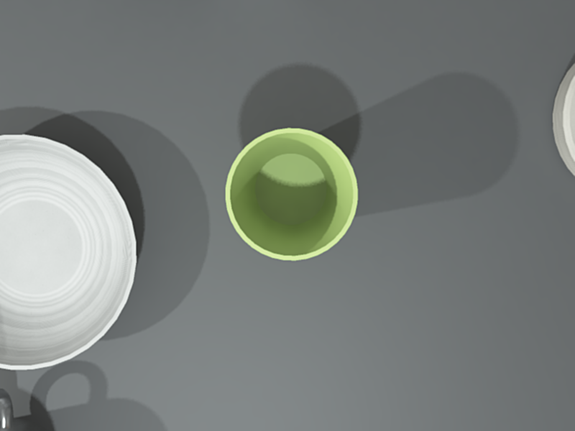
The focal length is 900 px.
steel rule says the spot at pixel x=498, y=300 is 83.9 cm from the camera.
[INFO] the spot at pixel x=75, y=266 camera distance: 83.2 cm.
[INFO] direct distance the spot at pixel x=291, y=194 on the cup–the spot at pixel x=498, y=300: 21.8 cm.
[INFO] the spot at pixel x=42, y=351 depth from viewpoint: 79.9 cm.
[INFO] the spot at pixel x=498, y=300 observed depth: 83.9 cm.
